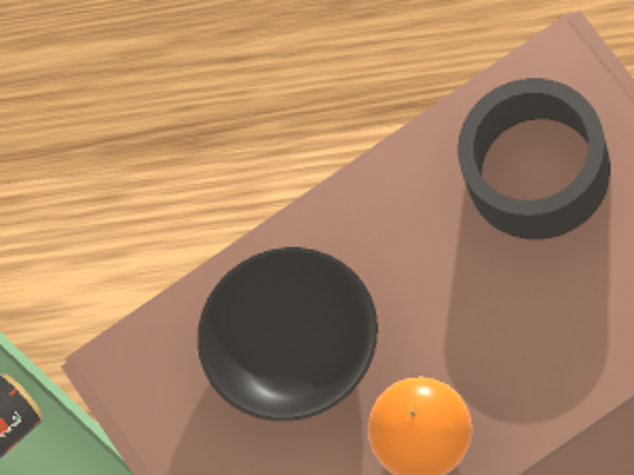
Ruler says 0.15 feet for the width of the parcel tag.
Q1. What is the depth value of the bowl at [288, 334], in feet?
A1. 7.7

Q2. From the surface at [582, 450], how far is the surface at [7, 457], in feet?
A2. 1.9

